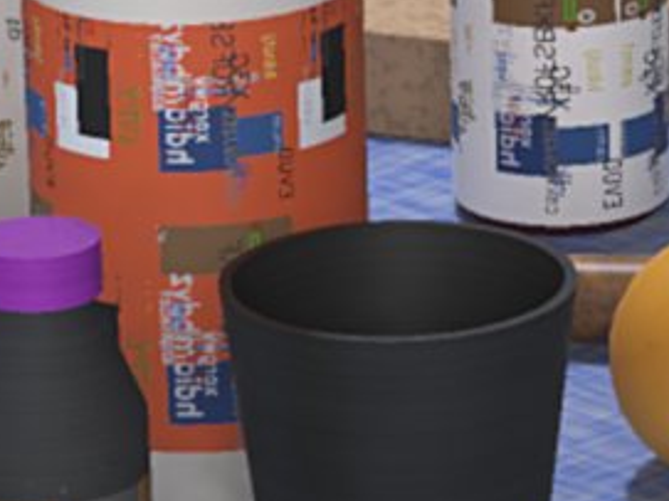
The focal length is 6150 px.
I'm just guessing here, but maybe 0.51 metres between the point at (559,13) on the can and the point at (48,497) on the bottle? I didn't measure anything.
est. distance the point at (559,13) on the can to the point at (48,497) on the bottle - 0.44 metres
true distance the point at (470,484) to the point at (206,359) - 0.11 metres
